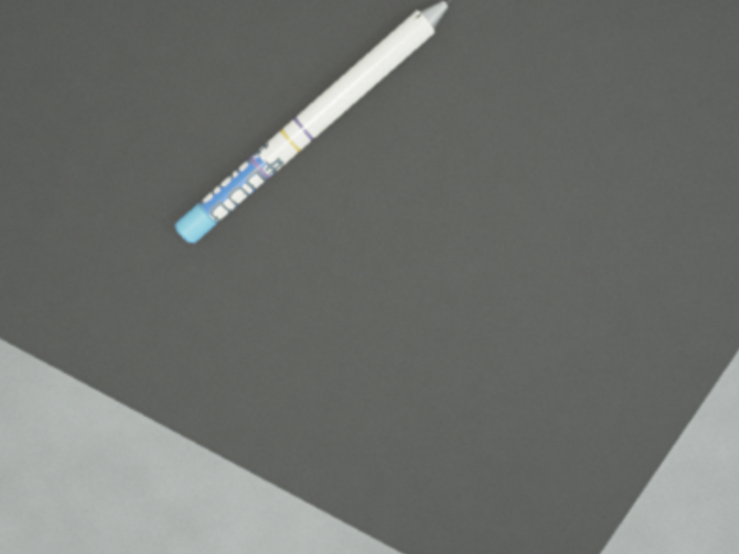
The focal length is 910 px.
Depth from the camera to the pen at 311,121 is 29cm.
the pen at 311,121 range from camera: 29cm
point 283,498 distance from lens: 32cm
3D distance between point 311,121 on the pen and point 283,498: 13cm
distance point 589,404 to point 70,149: 19cm
